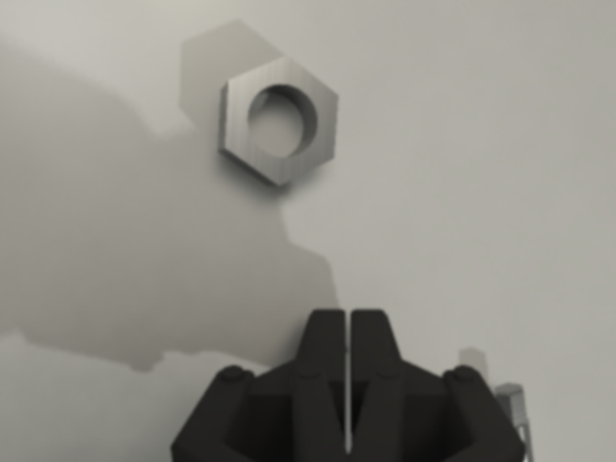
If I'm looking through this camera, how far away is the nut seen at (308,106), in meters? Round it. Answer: Estimated at 0.15m.
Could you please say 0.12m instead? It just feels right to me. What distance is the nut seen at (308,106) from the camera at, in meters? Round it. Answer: Its depth is about 0.15m.
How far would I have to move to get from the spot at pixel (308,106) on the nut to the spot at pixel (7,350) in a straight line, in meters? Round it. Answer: approx 0.09m
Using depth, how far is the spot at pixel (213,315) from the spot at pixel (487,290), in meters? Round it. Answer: Around 0.08m, point to point.
